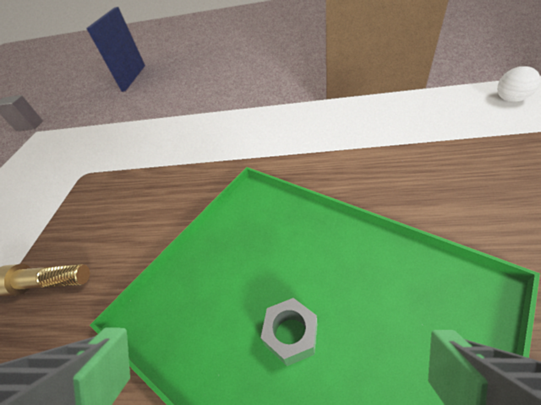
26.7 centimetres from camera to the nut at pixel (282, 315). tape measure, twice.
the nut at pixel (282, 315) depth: 26.7 centimetres
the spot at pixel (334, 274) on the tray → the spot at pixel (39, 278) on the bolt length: 32.7 centimetres
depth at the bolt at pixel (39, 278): 32.6 centimetres
